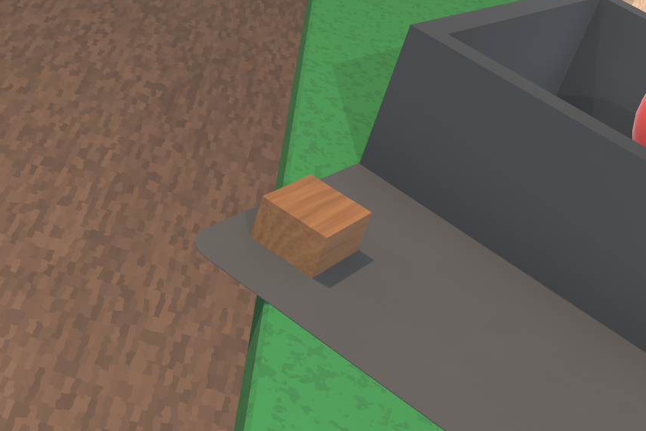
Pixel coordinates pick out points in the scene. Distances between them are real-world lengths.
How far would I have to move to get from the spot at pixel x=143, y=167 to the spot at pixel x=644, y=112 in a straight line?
50.6 in
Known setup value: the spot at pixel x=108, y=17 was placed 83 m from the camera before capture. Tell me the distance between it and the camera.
About 83 in, going by the photo. Is 83 m a typo?
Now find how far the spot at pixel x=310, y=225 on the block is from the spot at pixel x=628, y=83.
11.2 in
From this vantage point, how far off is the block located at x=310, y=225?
17 in
